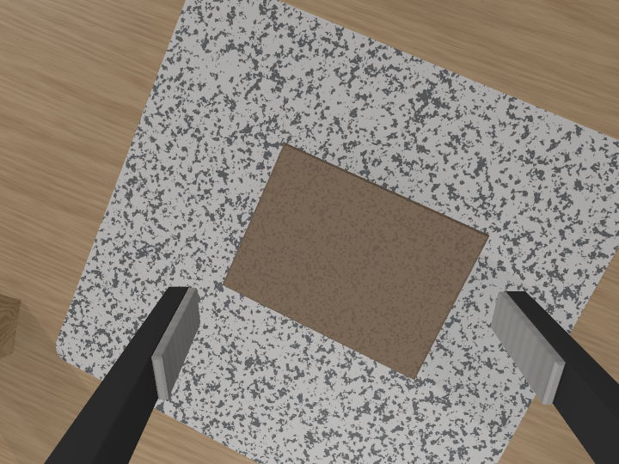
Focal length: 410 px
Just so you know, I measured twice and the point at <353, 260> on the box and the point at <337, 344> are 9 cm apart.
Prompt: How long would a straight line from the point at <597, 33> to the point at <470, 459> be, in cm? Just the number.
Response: 18

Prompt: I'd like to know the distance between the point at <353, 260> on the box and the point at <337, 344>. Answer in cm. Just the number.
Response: 9

